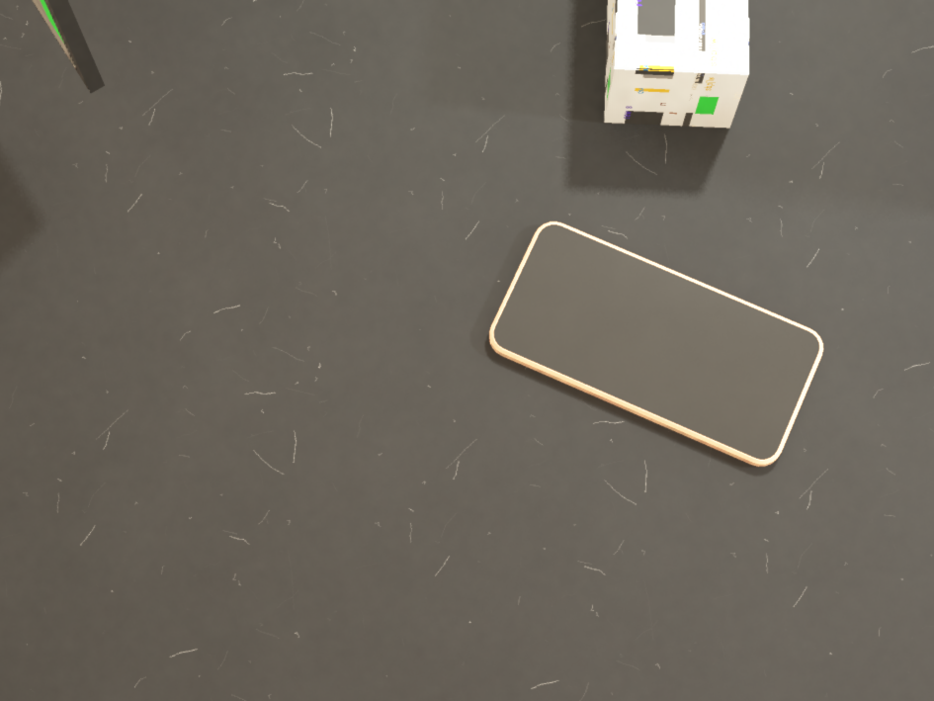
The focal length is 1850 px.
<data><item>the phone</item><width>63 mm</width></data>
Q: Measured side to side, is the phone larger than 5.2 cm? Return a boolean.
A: True
